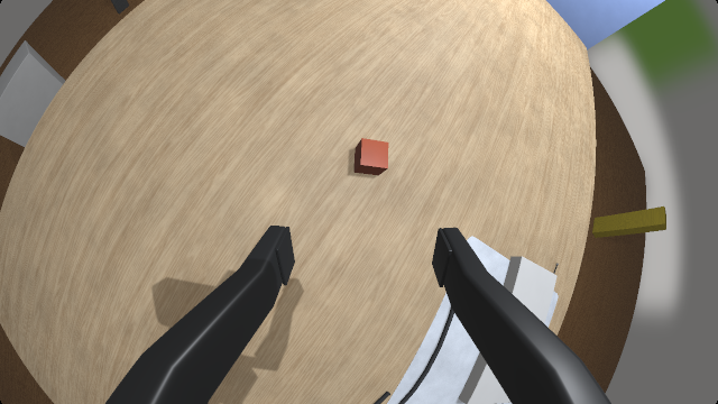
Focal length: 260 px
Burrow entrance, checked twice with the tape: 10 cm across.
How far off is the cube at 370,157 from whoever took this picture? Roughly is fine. 26 cm
